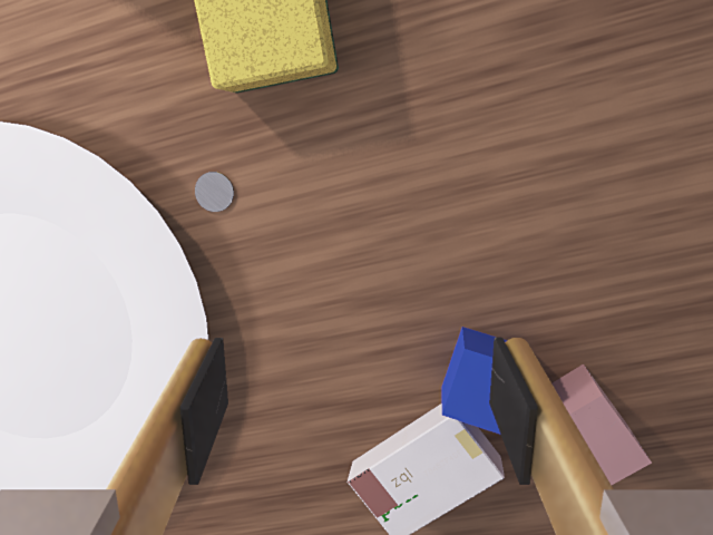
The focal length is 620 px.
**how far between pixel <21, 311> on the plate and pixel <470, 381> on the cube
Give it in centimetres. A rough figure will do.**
It's about 28cm.

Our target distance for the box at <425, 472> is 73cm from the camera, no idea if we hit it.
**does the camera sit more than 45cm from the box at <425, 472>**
no

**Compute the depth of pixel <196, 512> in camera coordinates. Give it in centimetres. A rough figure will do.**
About 40cm.

